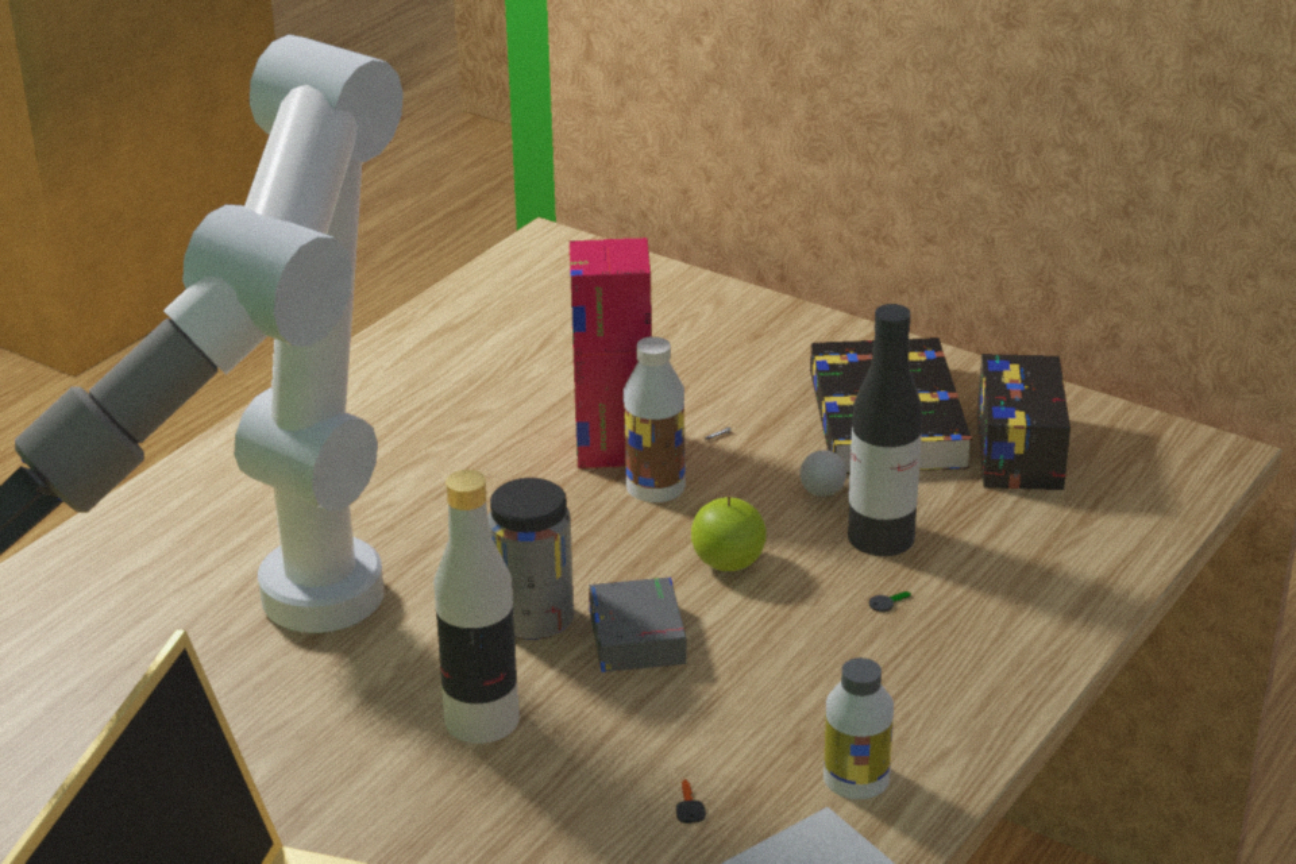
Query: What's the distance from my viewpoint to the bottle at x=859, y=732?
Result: The distance from the camera to the bottle at x=859, y=732 is 1.69 m.
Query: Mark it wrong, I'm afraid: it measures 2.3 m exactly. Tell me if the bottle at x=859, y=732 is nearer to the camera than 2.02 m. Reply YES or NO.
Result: NO
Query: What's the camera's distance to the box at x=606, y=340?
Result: Measured from the camera, the box at x=606, y=340 is 2.78 m away.
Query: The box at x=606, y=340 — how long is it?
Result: The overall length of the box at x=606, y=340 works out to 0.3 m.
